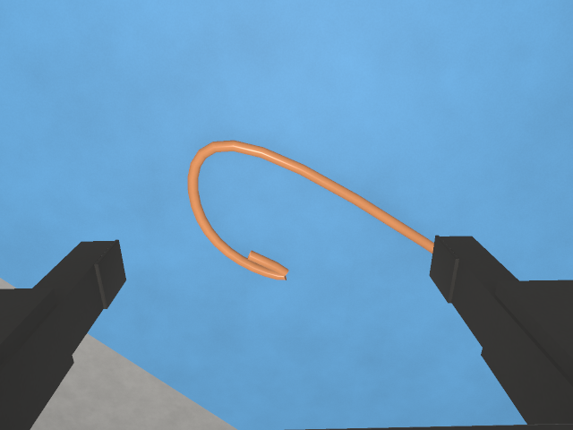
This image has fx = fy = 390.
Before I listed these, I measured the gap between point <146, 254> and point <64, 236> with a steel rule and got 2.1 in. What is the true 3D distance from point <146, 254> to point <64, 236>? 2.1 in
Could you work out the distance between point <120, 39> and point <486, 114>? 7.9 in
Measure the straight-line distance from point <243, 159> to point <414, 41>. 4.4 in
